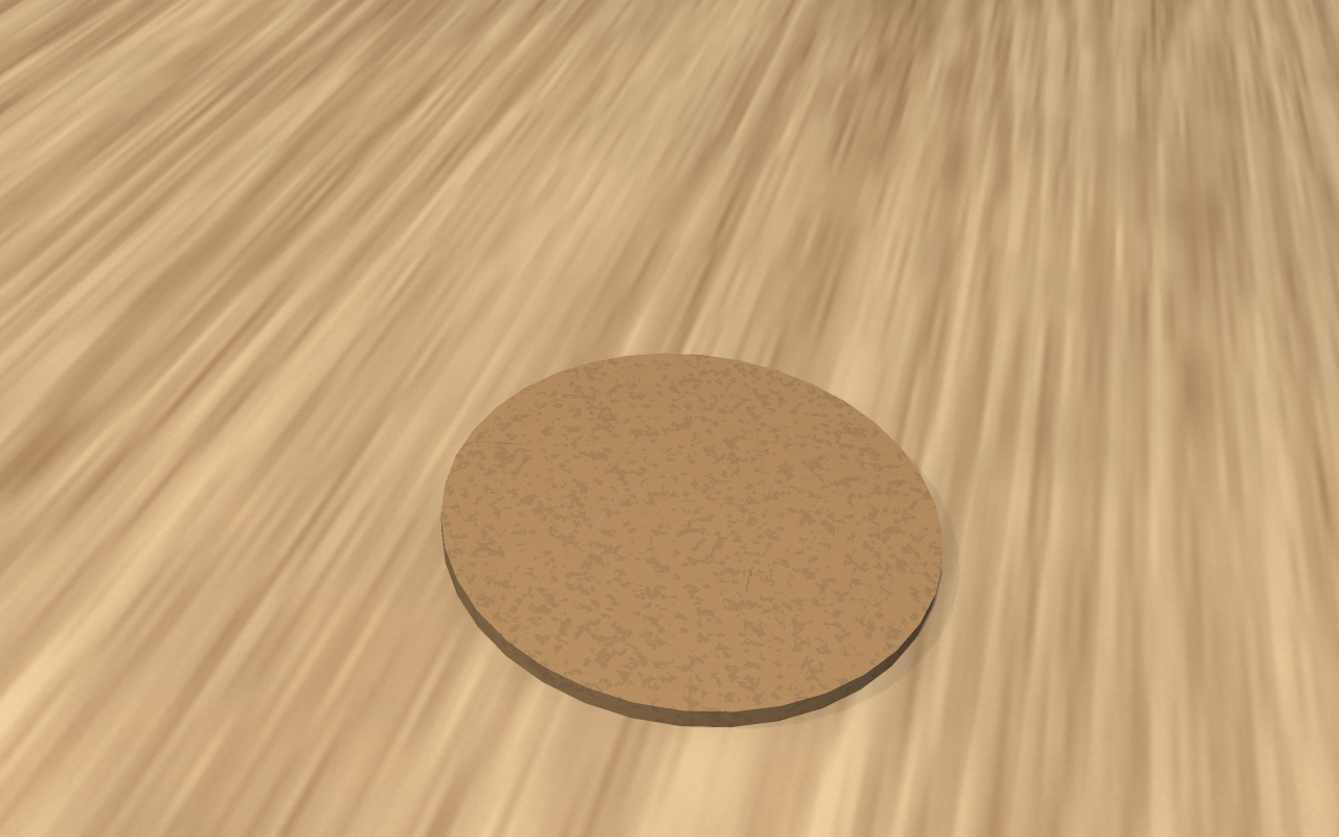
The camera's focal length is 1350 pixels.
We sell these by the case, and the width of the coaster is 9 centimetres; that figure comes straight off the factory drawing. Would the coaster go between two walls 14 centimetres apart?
yes

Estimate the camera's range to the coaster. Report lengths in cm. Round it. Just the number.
24

